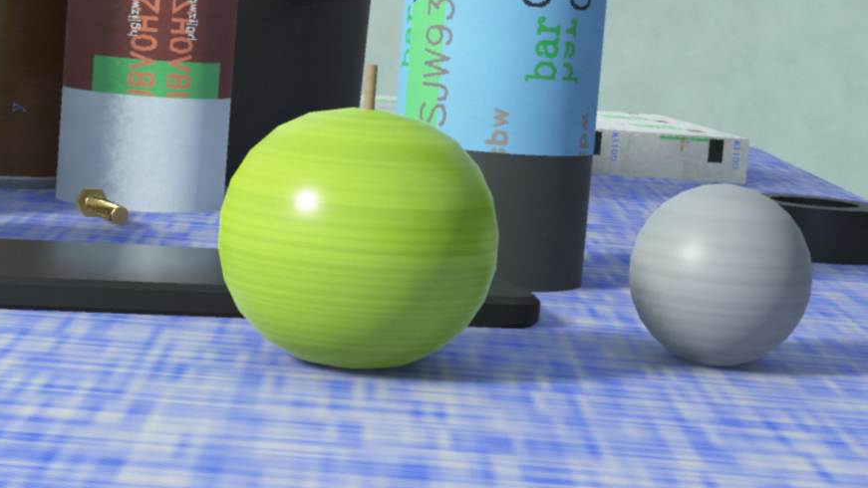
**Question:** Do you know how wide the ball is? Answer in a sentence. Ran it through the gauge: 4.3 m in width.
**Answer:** It looks closer to 4.3 centimetres, so I'd double-check that 4.3 m.

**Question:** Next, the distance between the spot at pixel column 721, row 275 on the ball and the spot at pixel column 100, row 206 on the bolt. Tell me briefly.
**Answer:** Looks like 27.4 centimetres.

